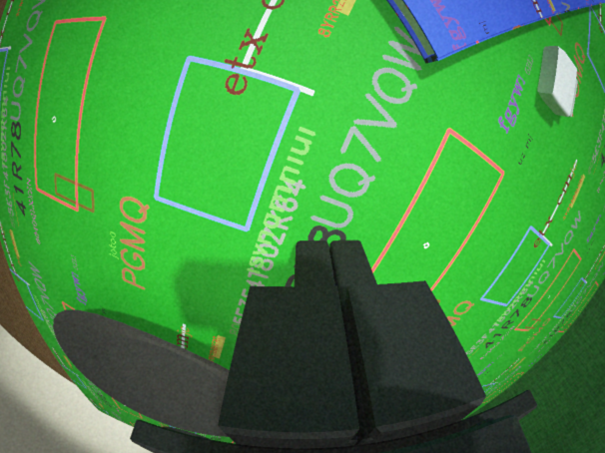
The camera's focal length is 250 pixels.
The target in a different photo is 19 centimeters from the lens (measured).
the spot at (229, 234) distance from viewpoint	10 centimeters
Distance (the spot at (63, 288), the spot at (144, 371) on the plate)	9 centimeters
